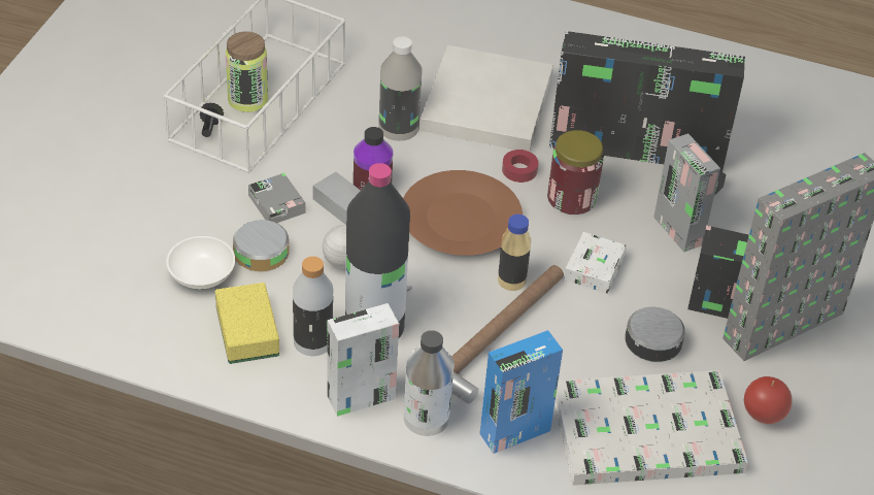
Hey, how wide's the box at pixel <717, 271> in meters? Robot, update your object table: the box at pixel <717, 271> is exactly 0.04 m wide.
0.04
